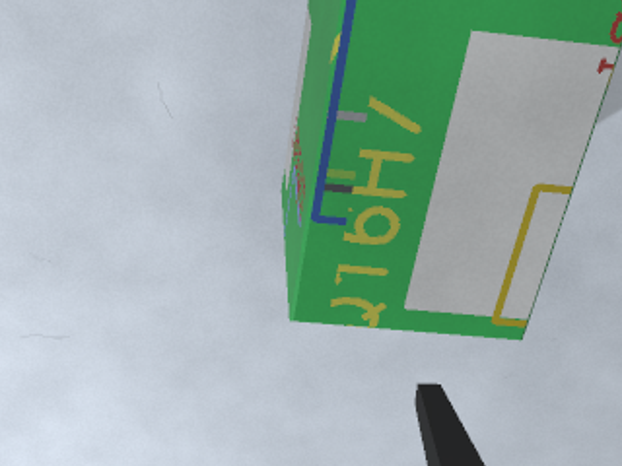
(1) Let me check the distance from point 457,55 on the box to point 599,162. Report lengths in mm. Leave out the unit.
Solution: 104
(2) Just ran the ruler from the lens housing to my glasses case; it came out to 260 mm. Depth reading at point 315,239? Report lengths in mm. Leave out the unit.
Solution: 170
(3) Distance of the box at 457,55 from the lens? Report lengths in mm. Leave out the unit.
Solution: 150
